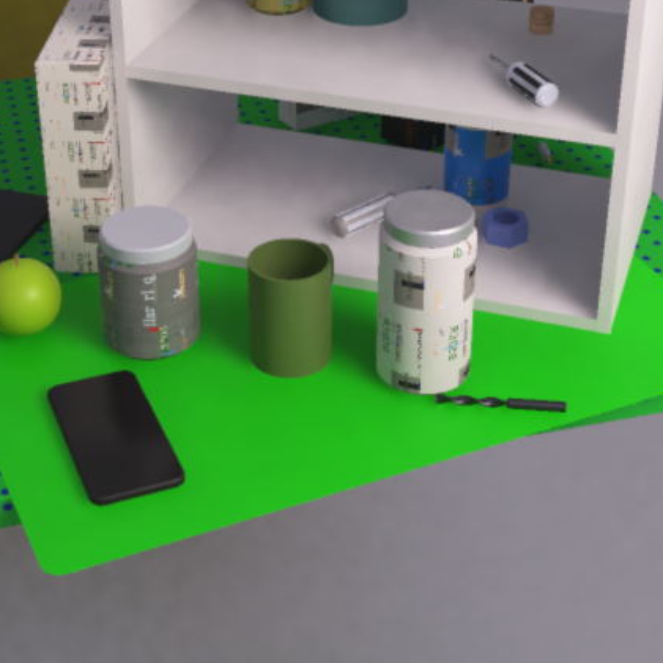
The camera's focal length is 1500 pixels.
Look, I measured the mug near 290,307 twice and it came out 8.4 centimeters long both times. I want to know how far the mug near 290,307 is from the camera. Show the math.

True size ≈ 8.4 cm (from the question)
Opposite edges: (290, 238), (290, 377)
Size in pixels = 377 - 238 = 139 px
Depth = focal length * true size / size in pixels = 1500 * 8.4 / 139 = 90.6 cm
